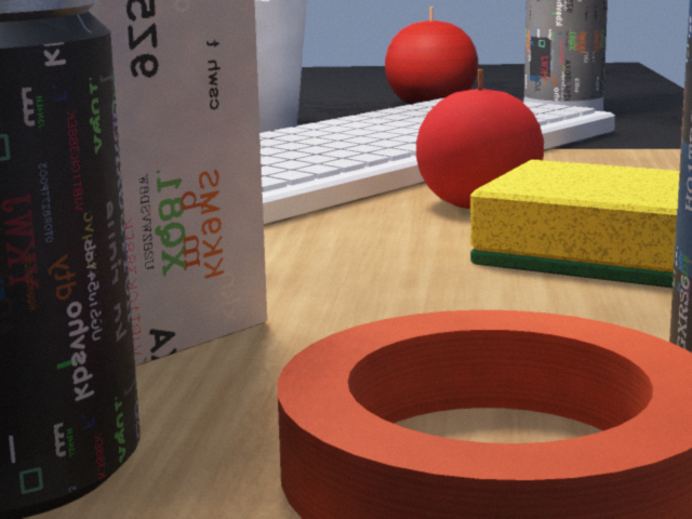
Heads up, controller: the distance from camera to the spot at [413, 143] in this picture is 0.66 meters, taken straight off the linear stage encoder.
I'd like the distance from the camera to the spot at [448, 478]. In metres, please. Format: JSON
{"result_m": 0.242}
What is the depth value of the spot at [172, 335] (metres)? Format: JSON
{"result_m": 0.381}
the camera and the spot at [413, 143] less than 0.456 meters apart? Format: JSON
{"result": false}
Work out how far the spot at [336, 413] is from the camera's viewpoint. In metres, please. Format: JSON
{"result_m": 0.274}
